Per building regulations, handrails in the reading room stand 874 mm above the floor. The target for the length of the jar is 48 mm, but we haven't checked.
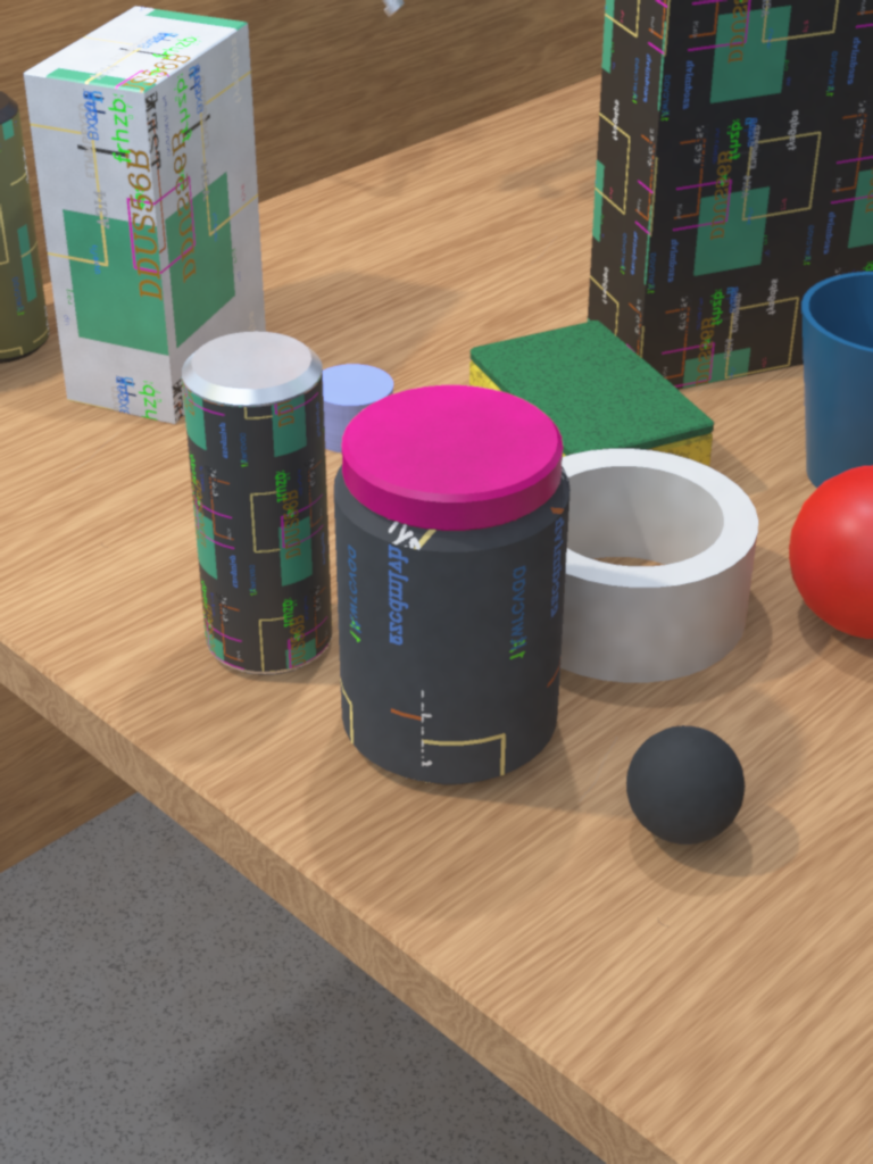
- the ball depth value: 630 mm
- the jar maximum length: 148 mm
